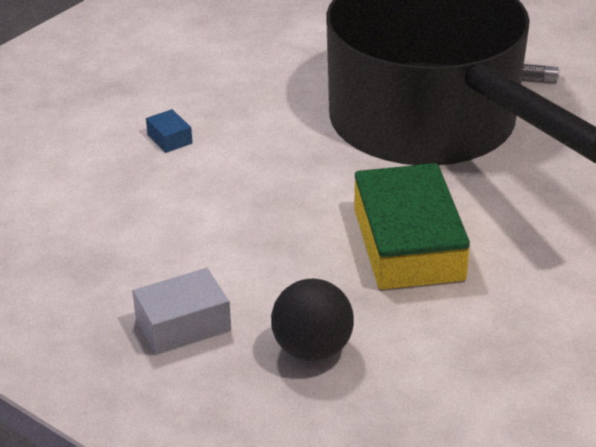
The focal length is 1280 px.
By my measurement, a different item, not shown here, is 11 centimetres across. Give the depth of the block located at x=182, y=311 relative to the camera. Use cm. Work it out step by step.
Real size ≈ 6.5 cm
Edges: (139, 324), (226, 296)
Size in the image = sqrt((226 - 139)^2 + (324 - 296)^2) = 91 px
Distance = focal length * real size / size in the image = 1280 * 6.5 / 91 = 91.4 cm
